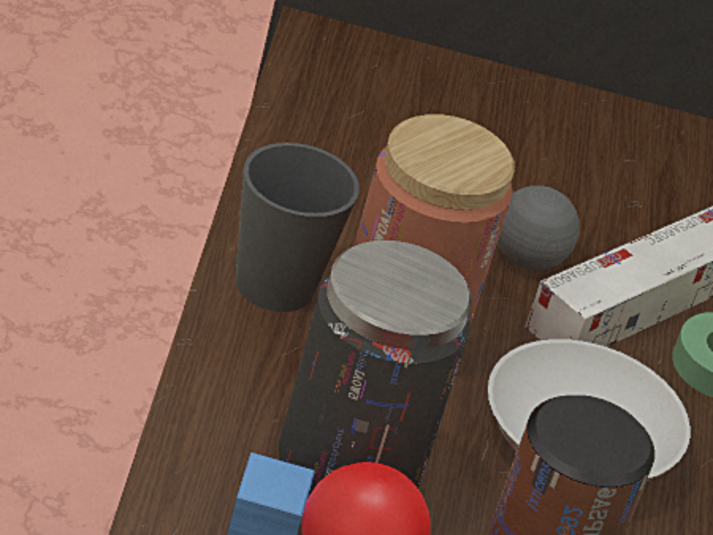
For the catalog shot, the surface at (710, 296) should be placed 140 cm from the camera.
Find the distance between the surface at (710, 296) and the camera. 175 cm
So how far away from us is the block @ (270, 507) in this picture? 144 cm
